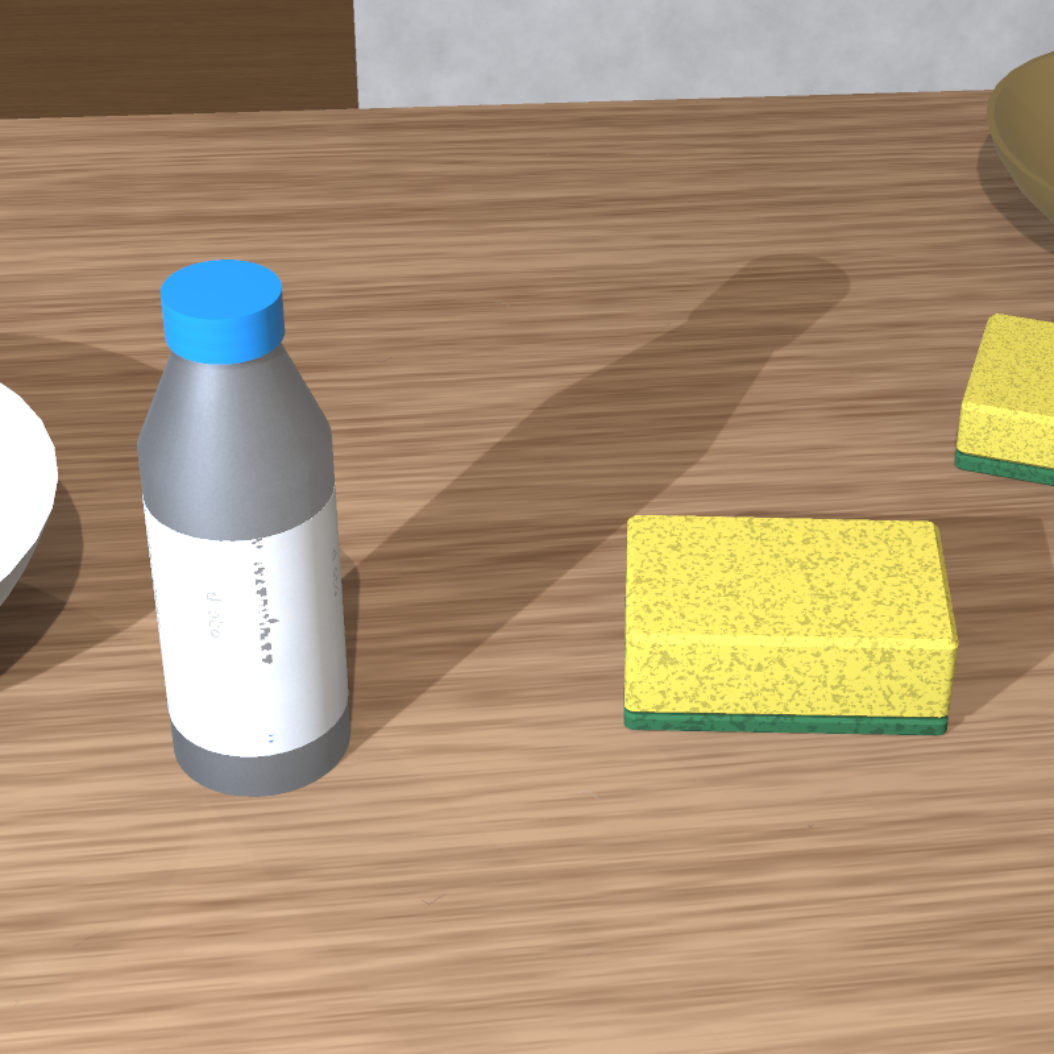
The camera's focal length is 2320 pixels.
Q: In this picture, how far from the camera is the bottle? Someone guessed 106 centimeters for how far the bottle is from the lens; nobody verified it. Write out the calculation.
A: Real size ≈ 4.9 cm
Edges: (148, 535), (336, 520)
Size in pixels = √((336 − 148)² + (535 − 520)²) = 189 px
Depth = focal length × real size / size in pixels = 2320 × 4.9 / 189 = 60.1 cm
